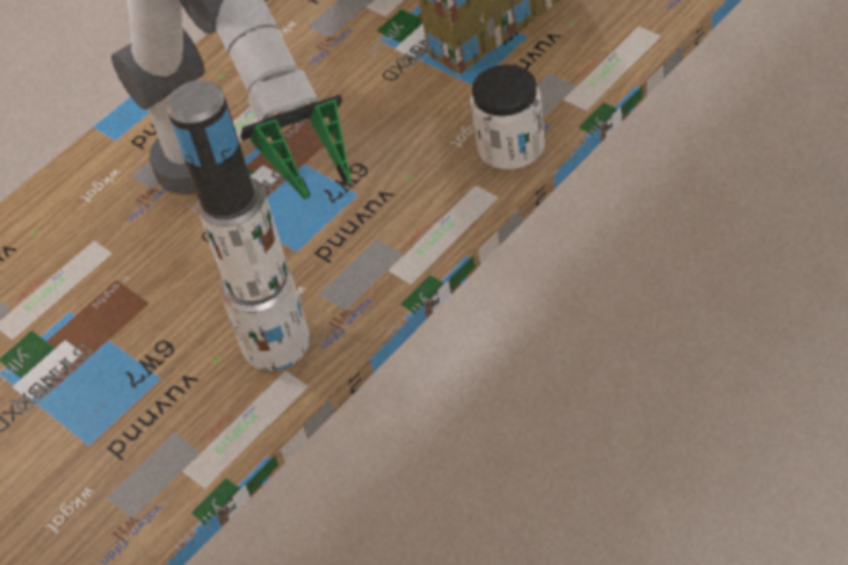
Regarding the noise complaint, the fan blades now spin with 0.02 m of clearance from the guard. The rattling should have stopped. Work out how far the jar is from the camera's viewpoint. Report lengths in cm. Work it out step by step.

Actual span ≈ 7.4 cm
Edge pixels: (475, 121), (541, 111)
Apparent span = √((541 − 475)² + (121 − 111)²) = 67 px
Focal length ≈ 1470 px
Depth = focal length × actual span / apparent span = 1470 × 7.4 / 67 = 162.4 cm
